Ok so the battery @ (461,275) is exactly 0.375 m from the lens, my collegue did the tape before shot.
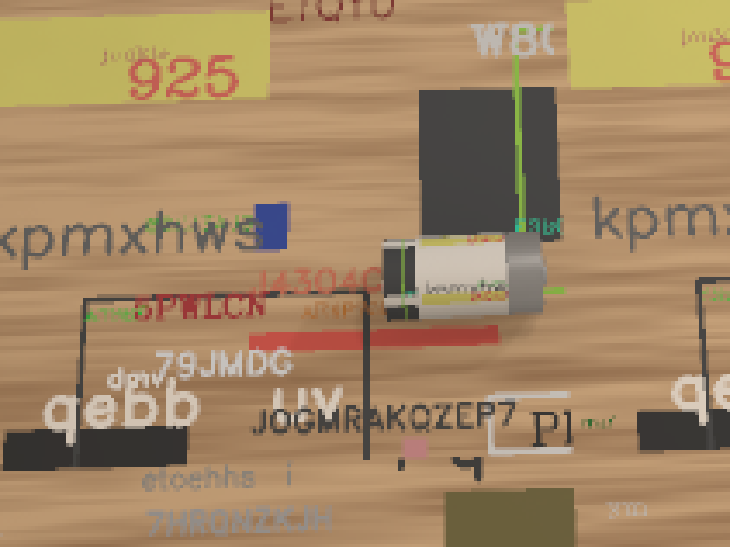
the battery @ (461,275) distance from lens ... 0.375 m
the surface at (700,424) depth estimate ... 0.379 m
